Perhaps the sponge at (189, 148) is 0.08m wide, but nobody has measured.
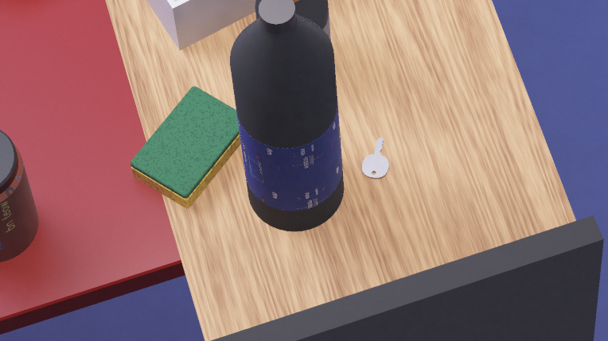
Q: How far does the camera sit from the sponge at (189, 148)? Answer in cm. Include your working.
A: Actual size ≈ 6.9 cm
Edge pixels: (161, 124), (219, 170)
Size in the image = √((219 − 161)² + (170 − 124)²) = 74 px
Focal length ≈ 2670 px
Depth = focal length × actual size ÷ size in the image = 2670 × 6.9 ÷ 74 = 249.0 cm
